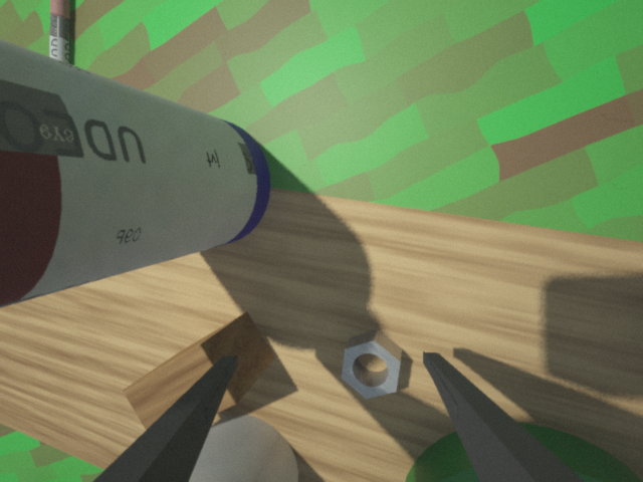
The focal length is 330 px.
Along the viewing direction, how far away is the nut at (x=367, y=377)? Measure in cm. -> 16 cm
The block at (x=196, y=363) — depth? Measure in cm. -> 14.4 cm
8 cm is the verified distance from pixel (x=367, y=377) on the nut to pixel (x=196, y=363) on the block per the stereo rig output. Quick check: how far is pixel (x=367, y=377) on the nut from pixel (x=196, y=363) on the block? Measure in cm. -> 8 cm
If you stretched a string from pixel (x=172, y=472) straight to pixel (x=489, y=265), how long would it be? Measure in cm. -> 13.4 cm
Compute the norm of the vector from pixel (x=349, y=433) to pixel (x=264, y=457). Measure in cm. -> 4.5 cm
